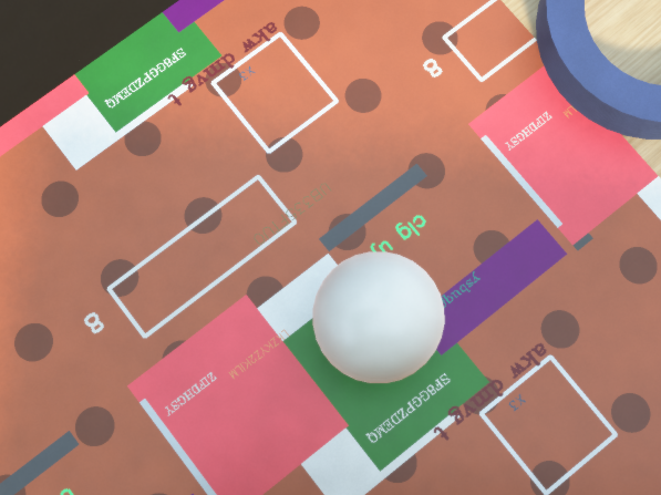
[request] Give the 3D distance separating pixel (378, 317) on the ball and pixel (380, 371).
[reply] 25 mm.
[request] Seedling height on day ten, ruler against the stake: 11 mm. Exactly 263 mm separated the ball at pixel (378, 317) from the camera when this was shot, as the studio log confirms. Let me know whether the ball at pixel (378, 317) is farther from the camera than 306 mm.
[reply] No.
